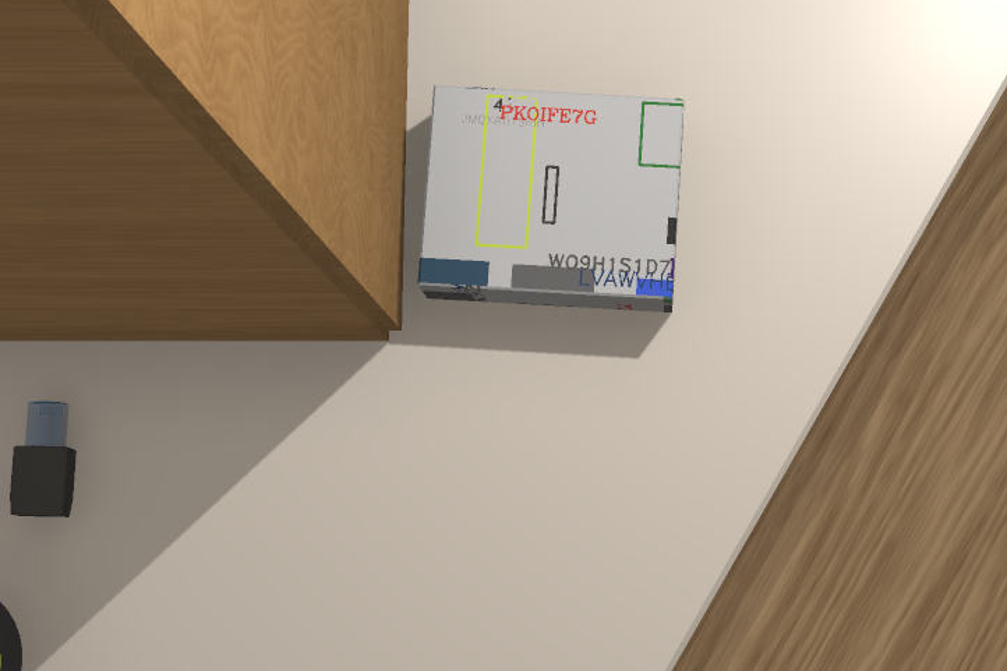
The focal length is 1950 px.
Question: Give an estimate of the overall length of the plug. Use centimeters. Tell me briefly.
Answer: It comes to about 4 cm.

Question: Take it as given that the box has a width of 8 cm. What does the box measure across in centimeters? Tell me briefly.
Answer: 8 cm wide.

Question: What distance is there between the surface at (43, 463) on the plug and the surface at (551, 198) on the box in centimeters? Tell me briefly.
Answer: 18 cm

